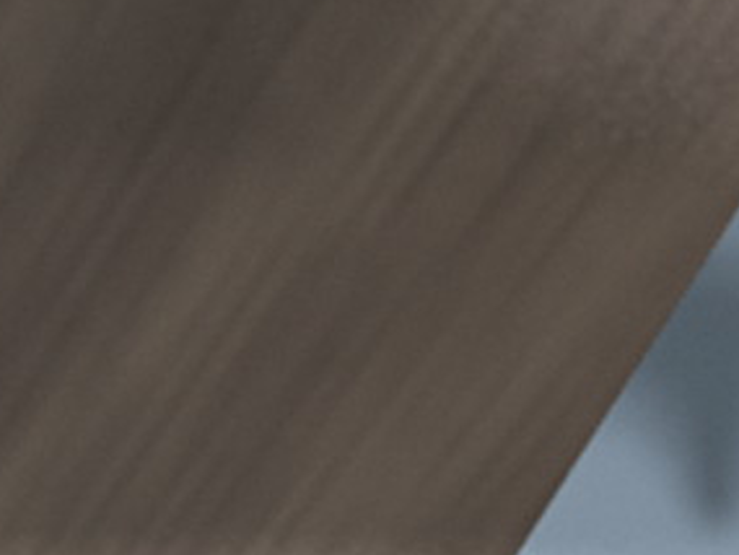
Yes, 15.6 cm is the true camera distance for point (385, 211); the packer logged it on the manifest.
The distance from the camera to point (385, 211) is 15.6 cm.
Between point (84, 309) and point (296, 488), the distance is 3.8 cm.
